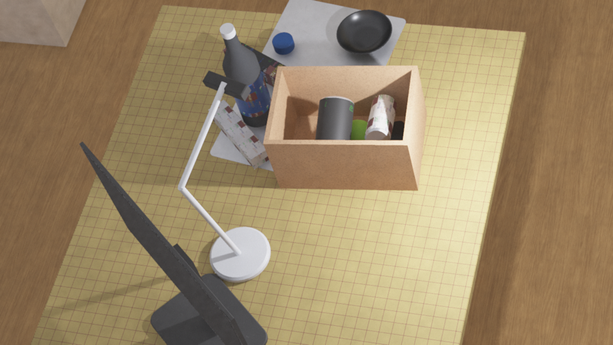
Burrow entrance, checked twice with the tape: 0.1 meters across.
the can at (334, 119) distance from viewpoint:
2.86 meters.
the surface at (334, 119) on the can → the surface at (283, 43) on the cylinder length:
0.37 meters.
